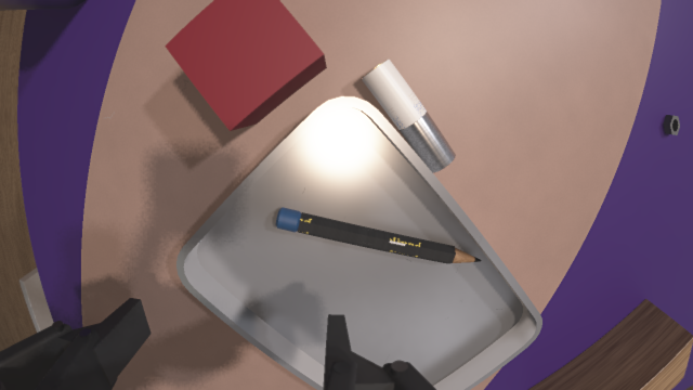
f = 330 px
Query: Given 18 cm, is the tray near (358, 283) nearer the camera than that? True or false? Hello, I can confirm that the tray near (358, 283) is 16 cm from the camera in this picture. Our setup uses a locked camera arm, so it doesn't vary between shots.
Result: true
